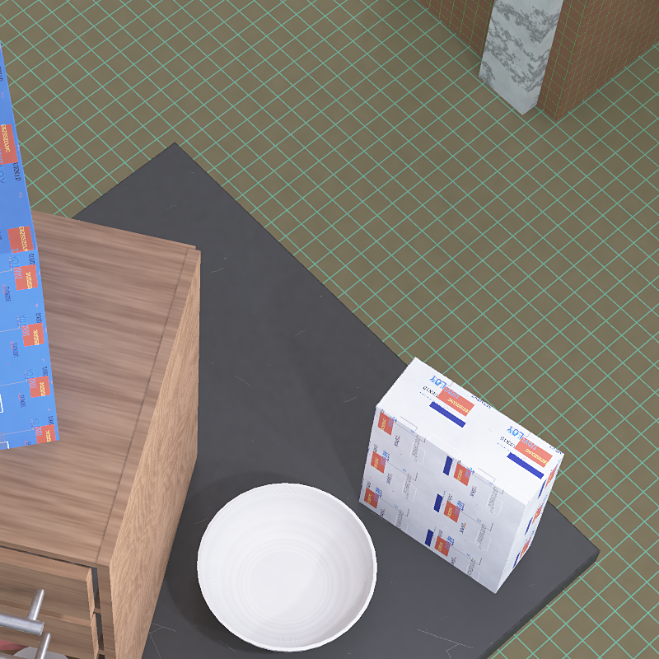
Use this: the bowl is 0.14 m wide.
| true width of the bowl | 0.14 m |
